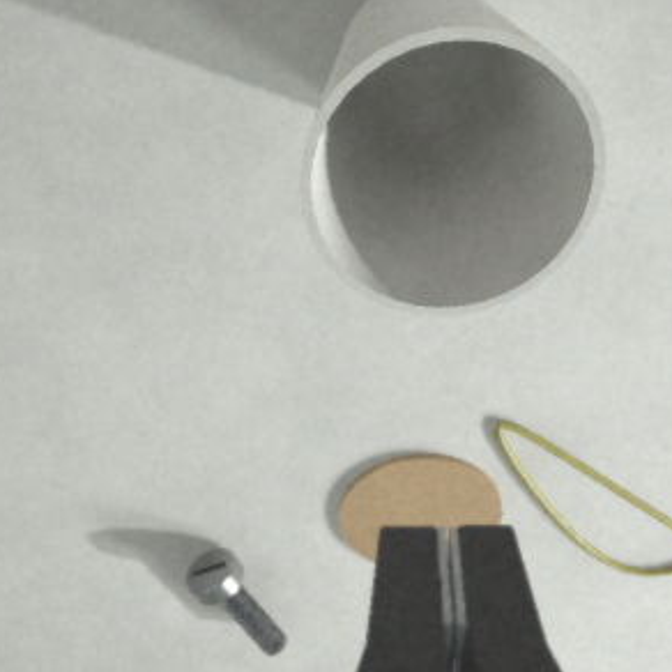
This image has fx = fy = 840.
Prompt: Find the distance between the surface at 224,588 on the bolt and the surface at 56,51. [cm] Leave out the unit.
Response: 26.2

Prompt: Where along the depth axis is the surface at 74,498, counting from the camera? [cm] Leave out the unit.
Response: 42.8

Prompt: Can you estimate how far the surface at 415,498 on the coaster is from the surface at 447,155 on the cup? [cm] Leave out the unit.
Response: 18.9

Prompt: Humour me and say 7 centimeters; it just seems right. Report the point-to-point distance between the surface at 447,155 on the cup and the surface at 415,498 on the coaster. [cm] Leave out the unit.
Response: 18.9

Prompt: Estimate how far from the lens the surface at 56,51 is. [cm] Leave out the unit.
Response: 30.4

